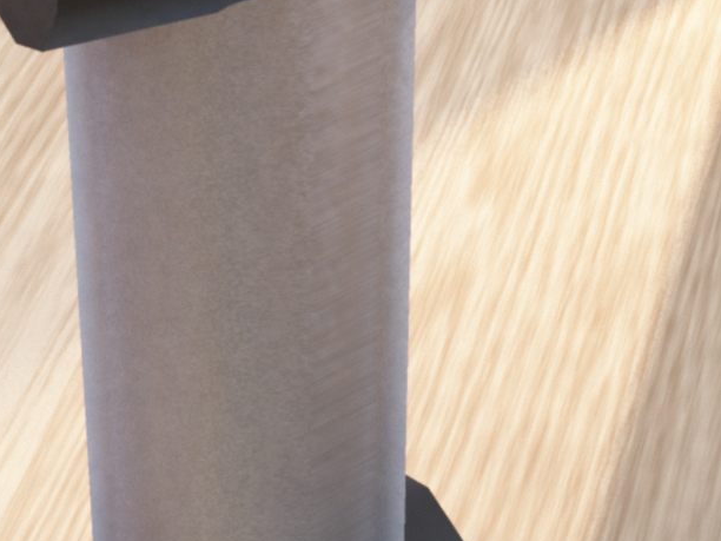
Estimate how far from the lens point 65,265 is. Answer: 121.5 centimetres.
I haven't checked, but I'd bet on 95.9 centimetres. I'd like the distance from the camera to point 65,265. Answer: 121.5 centimetres.
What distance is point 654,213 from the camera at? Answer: 123.3 centimetres.
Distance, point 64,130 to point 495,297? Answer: 20.1 centimetres.
